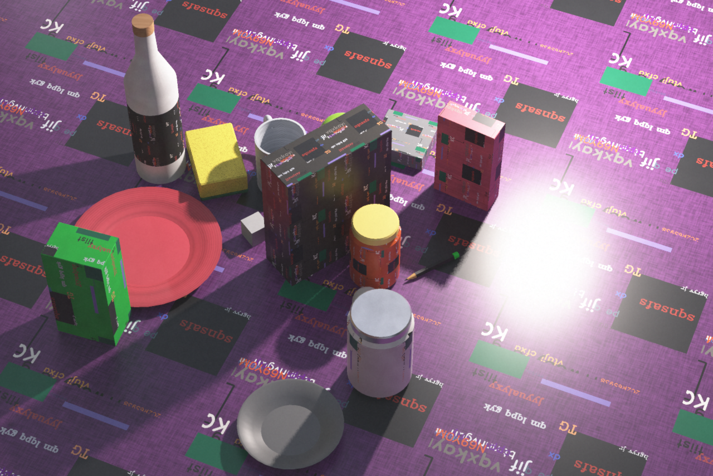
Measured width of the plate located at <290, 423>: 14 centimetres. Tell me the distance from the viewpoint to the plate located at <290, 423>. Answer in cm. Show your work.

Physical span ≈ 14.0 cm (given)
Edge pixels: (237, 423), (343, 423)
Apparent span = 343 − 237 = 106 px
Focal length ≈ 1690 px
Depth = focal length × physical span ÷ apparent span = 1690 × 14.0 ÷ 106 = 223.2 cm
